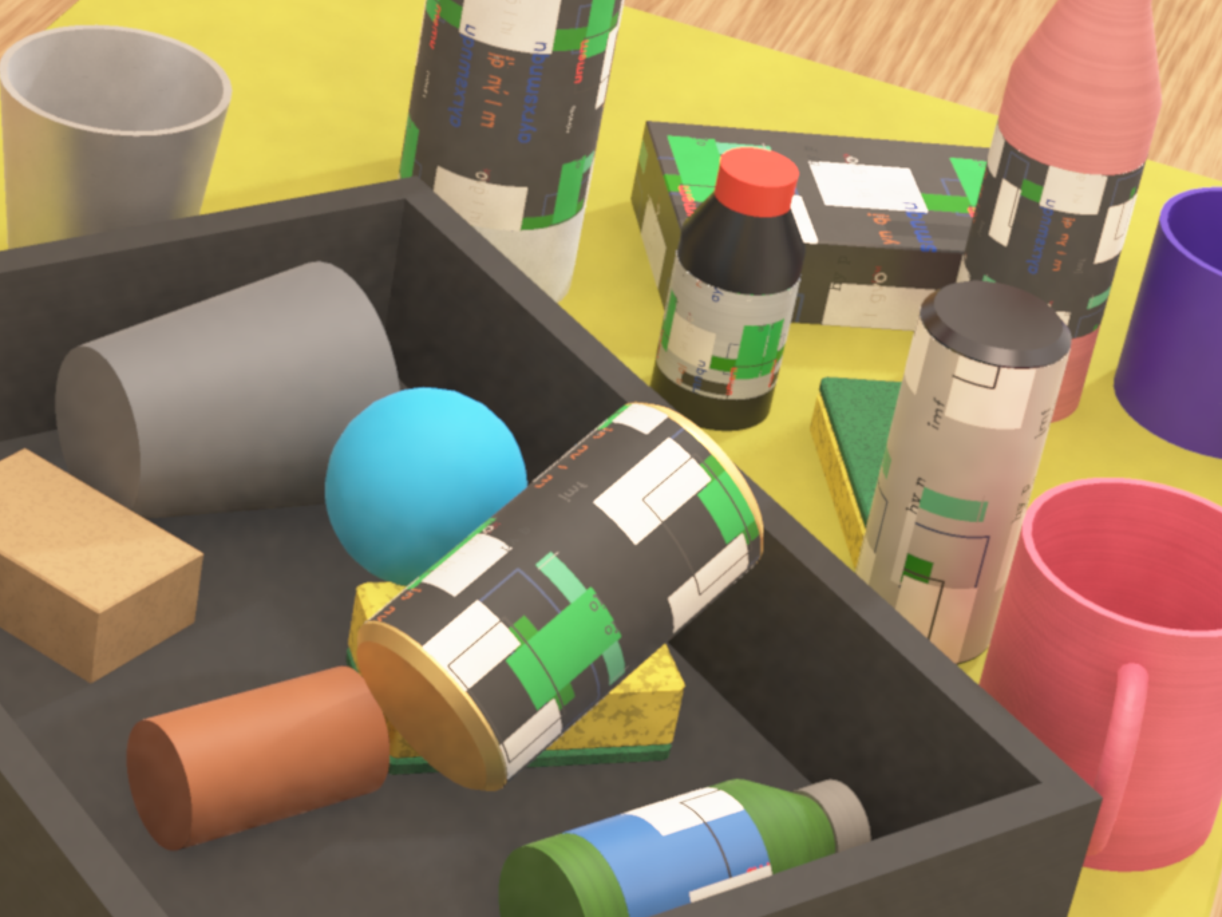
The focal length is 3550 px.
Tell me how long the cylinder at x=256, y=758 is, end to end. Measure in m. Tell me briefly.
Estimated 0.081 m.
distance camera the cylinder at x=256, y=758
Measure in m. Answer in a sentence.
The cylinder at x=256, y=758 sits about 1.088 m away.
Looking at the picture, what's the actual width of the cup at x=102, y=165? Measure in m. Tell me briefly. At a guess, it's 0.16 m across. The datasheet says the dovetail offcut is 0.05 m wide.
Somewhere near 0.079 m.
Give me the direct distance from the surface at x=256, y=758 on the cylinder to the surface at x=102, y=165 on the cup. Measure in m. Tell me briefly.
Looks like 0.279 m.
